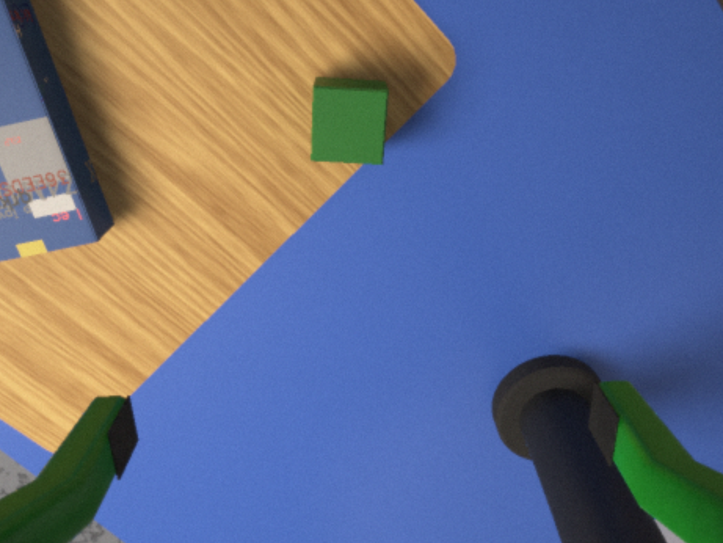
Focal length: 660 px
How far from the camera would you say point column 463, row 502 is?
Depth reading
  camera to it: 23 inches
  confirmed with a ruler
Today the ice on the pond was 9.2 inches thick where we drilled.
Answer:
23 inches
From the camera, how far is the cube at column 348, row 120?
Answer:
around 16 inches
